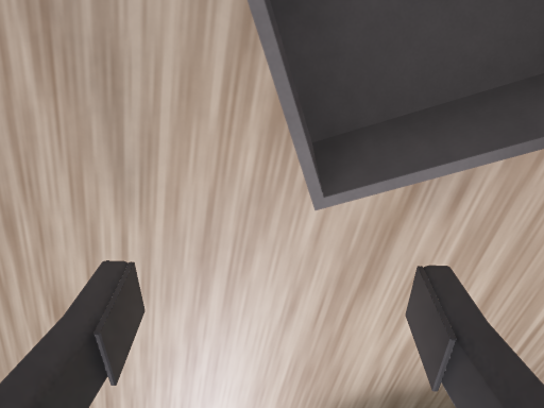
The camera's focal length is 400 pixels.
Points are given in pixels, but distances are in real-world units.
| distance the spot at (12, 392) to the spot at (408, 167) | 0.097 m. |
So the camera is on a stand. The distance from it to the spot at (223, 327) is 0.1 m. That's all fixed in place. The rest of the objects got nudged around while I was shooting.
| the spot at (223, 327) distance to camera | 0.1 m. |
